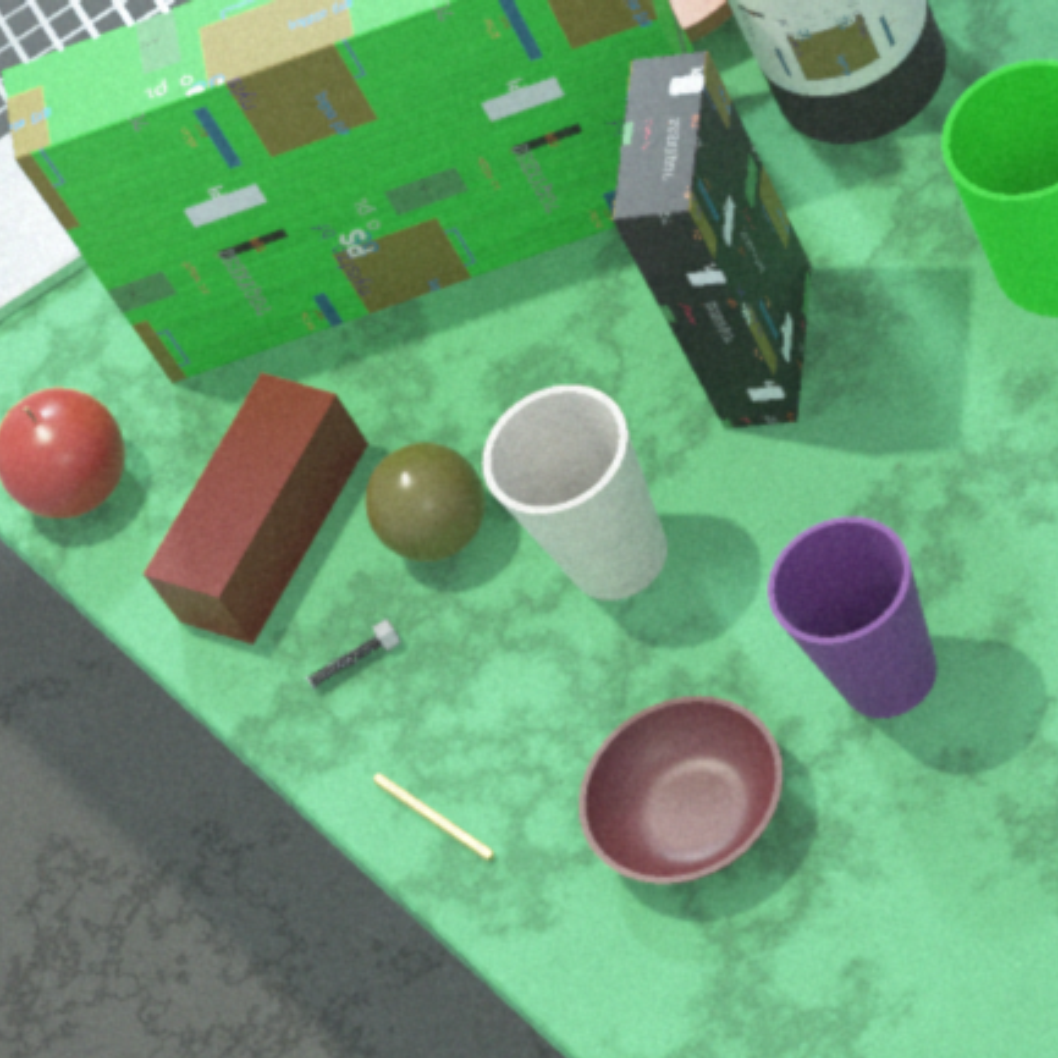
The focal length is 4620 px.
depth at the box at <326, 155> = 2.19 m
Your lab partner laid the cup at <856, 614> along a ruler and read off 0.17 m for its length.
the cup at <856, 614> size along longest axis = 0.17 m
